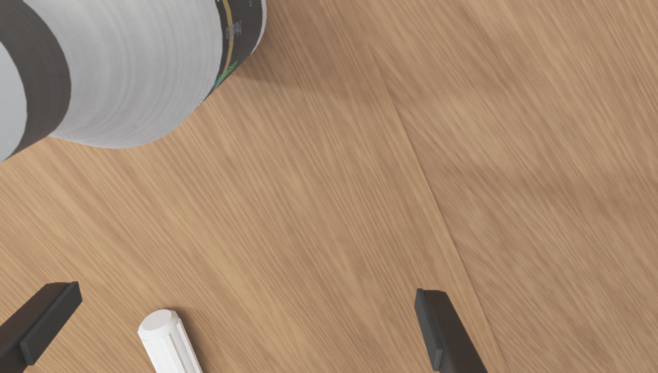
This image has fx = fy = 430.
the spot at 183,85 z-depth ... 110 mm.
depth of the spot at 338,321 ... 306 mm.
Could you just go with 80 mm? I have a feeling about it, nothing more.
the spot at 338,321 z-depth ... 306 mm.
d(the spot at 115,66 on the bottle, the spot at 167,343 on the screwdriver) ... 238 mm.
